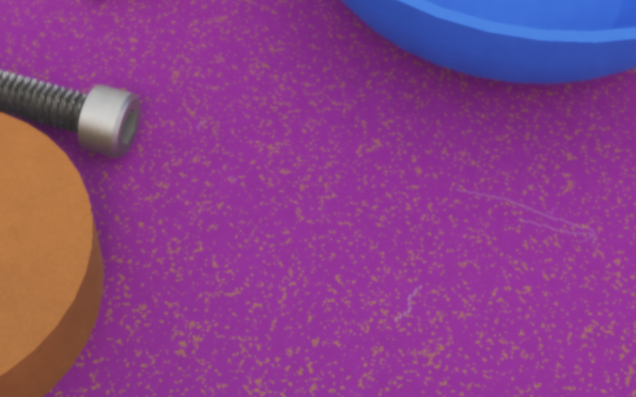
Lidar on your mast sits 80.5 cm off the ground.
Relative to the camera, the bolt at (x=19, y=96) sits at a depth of 22.4 cm.
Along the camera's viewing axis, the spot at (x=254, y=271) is 21.5 cm out.
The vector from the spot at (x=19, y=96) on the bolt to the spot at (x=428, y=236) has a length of 9.8 cm.
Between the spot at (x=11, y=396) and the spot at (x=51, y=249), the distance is 2.9 cm.
